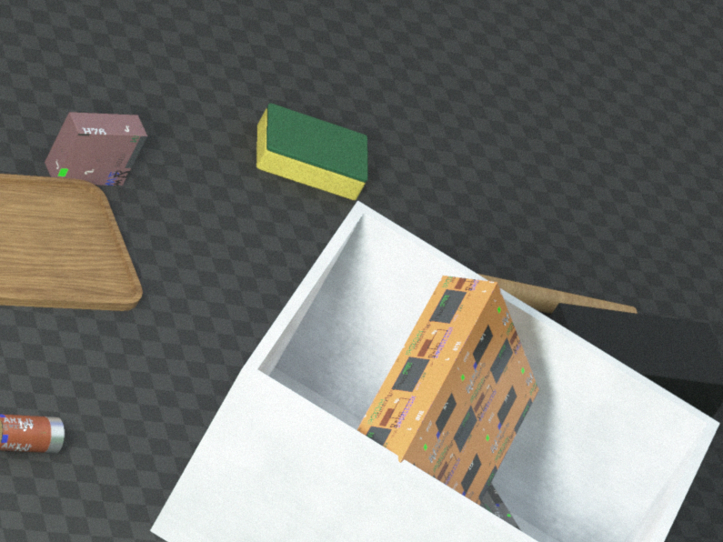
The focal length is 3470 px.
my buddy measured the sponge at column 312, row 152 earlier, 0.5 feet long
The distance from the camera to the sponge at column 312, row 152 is 14.9 feet.
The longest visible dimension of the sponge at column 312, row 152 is 0.5 feet.
